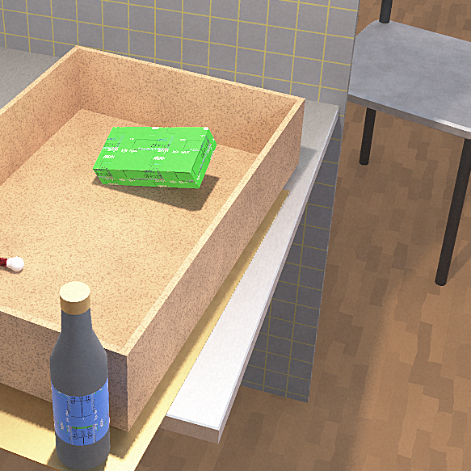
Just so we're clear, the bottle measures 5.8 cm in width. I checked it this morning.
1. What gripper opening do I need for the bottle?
The span of the bottle from edge to edge is 5.8 cm.
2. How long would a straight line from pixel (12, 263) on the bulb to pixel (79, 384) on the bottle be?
Measured in 3D, the distance from pixel (12, 263) on the bulb to pixel (79, 384) on the bottle is 36.2 cm.
